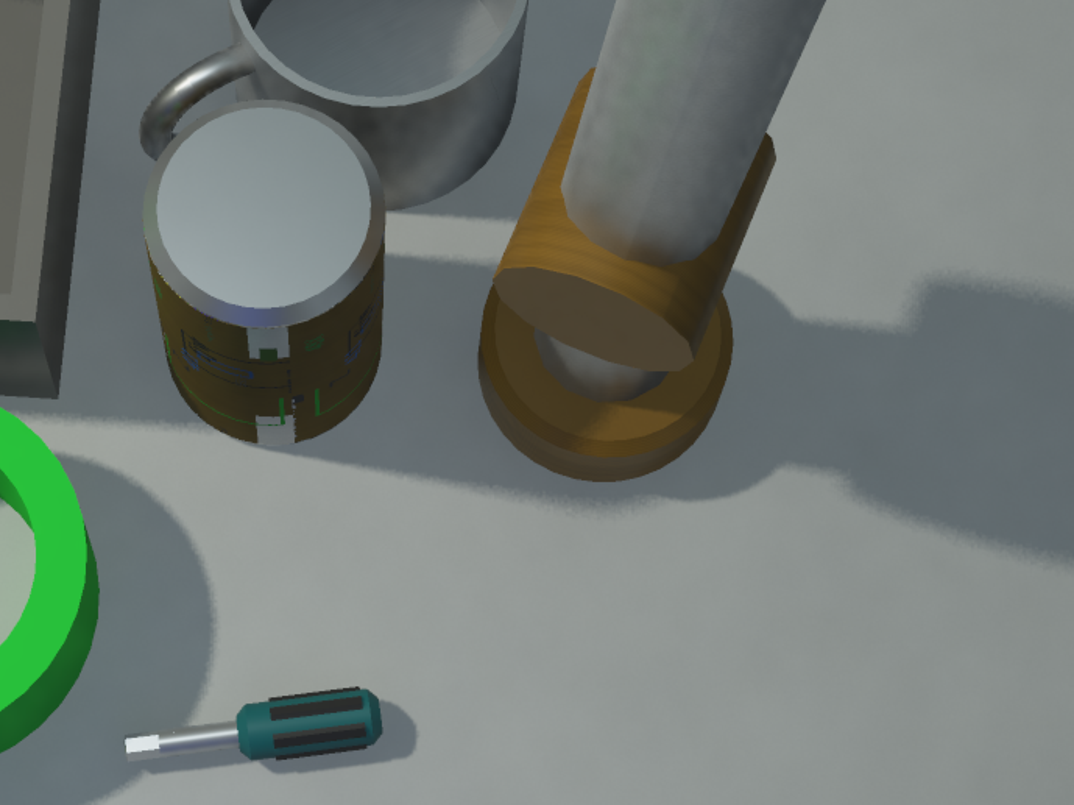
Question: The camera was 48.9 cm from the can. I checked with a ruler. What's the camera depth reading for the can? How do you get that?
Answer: Depth = 48.9 cm (your figure)
So the depth is 48.9 cm.
